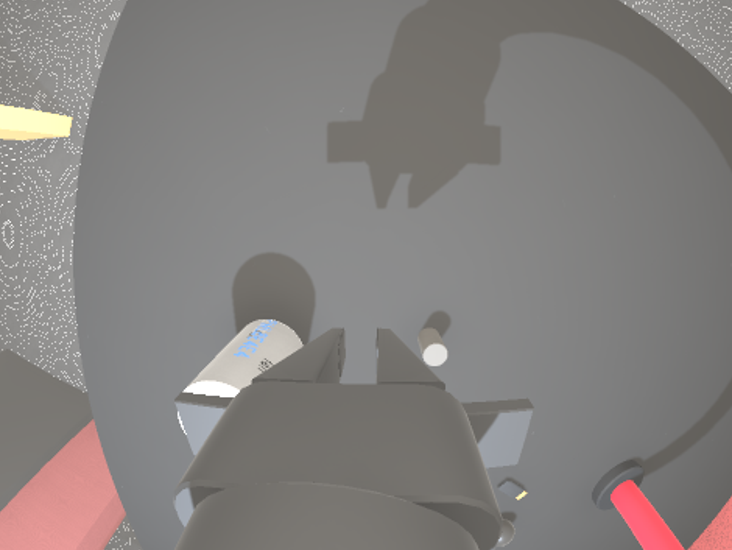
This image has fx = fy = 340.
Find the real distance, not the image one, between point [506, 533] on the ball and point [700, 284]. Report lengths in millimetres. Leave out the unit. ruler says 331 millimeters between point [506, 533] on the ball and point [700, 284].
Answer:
331
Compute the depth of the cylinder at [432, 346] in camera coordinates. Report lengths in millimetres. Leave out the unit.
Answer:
208
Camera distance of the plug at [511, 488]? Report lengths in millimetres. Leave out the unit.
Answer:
264
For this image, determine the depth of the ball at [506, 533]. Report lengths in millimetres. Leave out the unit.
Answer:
253
